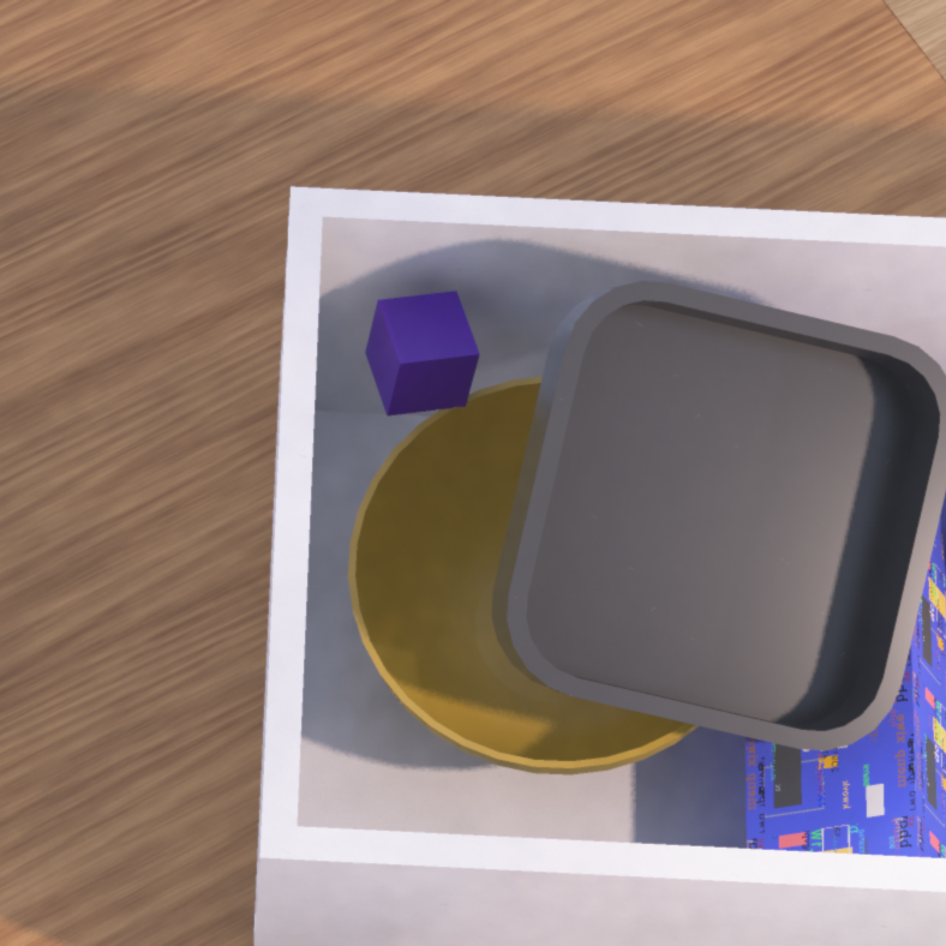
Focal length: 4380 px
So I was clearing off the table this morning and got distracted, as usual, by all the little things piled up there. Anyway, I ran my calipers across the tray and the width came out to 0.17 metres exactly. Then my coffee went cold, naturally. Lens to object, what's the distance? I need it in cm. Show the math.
Actual size ≈ 17.0 cm (as stated)
Edge pixels: (522, 467), (928, 560)
Apparent size = √((928 - 522)² + (560 - 467)²) = 417 px
Distance from the camera = focal length × actual size / apparent size = 4380 × 17.0 / 417 = 178.6 cm
